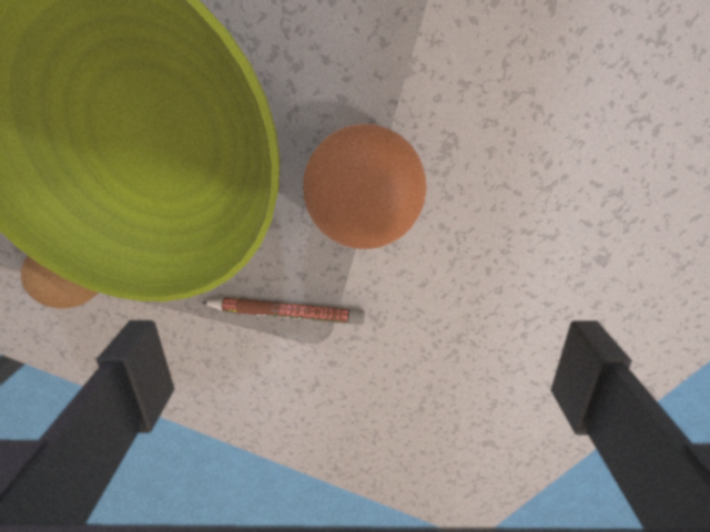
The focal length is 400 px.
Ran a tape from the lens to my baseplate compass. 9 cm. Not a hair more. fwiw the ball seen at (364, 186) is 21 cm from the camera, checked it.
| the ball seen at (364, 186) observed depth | 21 cm |
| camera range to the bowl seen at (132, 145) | 28 cm |
